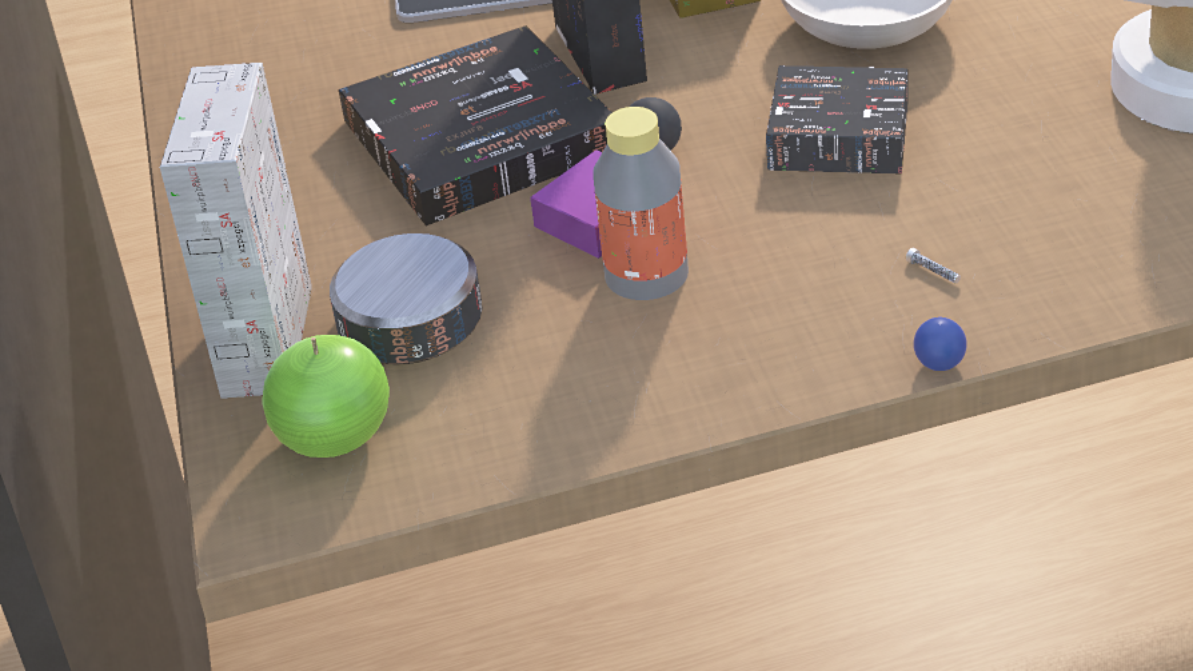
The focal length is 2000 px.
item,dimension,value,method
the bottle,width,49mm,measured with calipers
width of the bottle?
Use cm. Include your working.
Actual size = 4.9 cm (given)
No estimate is needed, so the answer is 4.9 cm.
